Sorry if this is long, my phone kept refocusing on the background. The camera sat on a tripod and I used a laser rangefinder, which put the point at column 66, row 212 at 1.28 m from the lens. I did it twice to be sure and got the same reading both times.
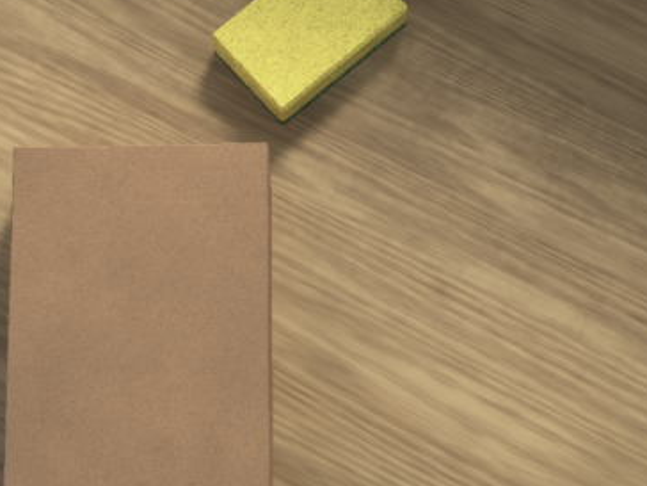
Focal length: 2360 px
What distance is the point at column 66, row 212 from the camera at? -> It's 1.28 m.
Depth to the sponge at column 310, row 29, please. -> Depth: 1.35 m.
